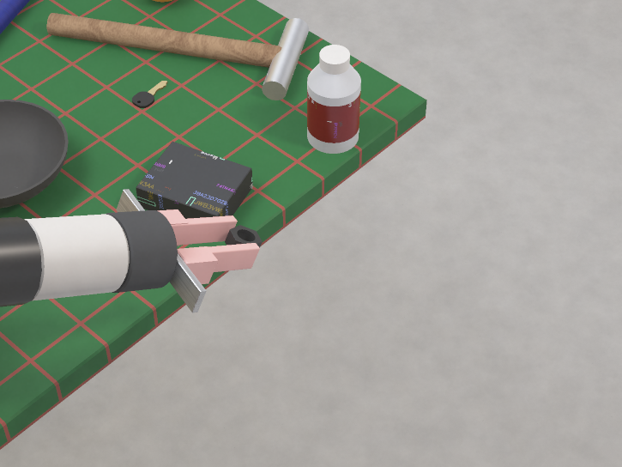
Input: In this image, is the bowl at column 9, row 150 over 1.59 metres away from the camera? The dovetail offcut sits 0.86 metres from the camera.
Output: No
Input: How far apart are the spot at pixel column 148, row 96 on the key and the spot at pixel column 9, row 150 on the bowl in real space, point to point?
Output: Roughly 0.16 metres
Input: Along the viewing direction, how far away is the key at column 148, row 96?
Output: Roughly 1.34 metres
